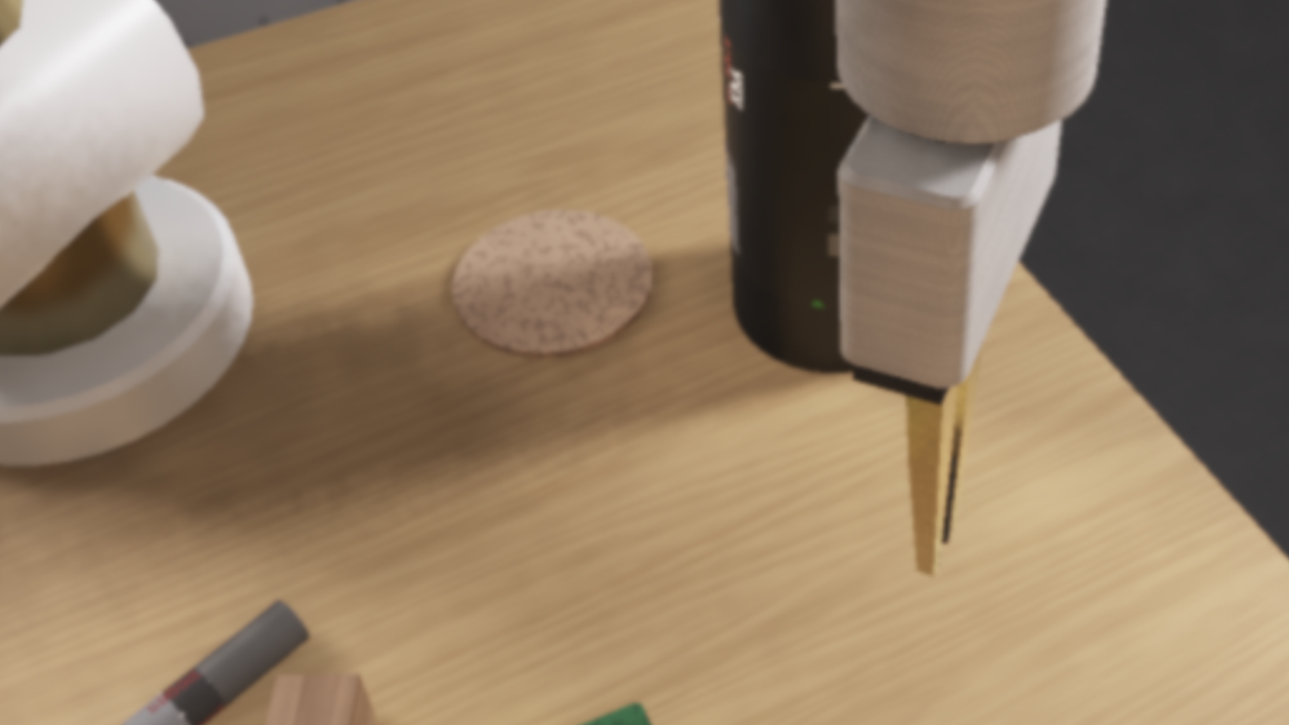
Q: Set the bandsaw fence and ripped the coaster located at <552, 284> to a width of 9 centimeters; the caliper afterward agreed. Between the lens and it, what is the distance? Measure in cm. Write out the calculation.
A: Real span = 9.0 cm (your figure)
Endpoints: (455, 284), (650, 284)
Apparent span = 650 - 455 = 195 px
Focal length ≈ 1540 px
Depth = focal length * real span / apparent span = 1540 * 9.0 / 195 = 71.1 cm
